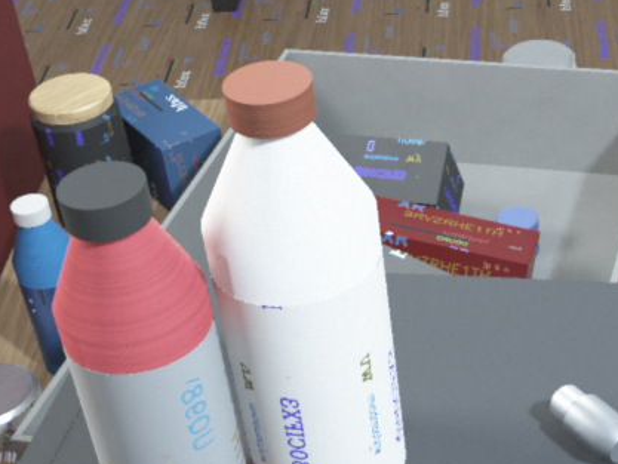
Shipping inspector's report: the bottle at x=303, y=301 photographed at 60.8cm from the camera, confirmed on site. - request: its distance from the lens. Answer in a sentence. No need to estimate: it's 60.8cm.
